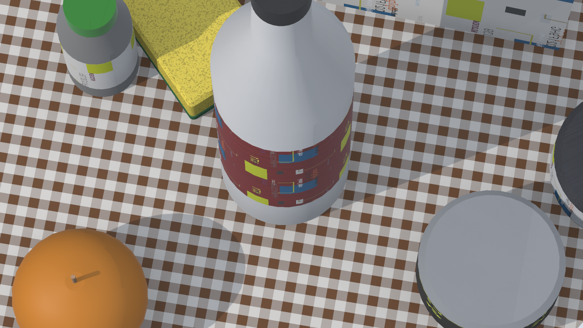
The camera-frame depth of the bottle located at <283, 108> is 1.27 m.
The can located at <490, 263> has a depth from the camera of 1.42 m.
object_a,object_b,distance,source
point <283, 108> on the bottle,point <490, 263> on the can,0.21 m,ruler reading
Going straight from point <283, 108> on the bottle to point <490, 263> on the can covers 0.21 m.
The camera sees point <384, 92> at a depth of 1.49 m.
